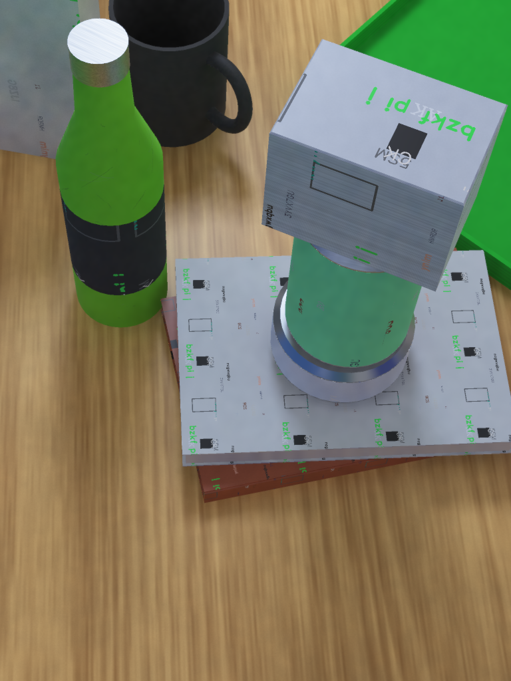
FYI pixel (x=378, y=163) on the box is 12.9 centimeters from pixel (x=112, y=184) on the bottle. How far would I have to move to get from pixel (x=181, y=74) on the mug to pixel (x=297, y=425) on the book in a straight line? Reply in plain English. I get 18.3 centimeters.
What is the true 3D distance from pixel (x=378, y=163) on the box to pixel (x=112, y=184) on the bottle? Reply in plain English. Straight line: 12.9 centimeters.
